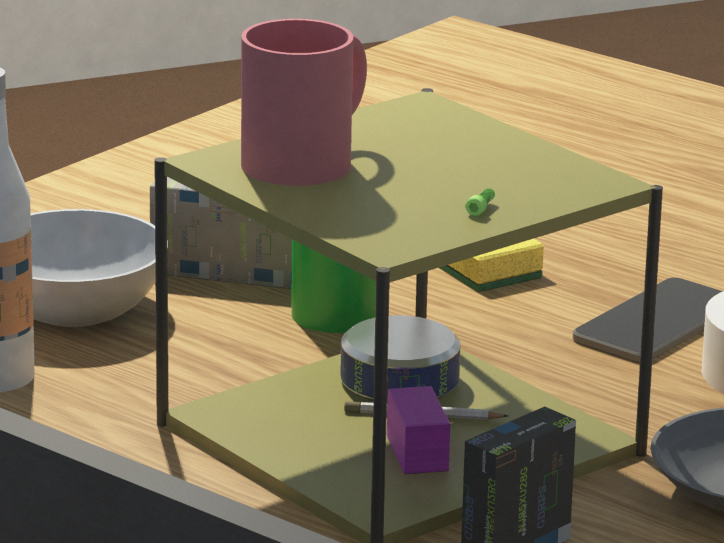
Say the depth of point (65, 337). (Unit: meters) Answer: 2.29 m
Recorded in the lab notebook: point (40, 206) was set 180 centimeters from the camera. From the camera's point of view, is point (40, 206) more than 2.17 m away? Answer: No
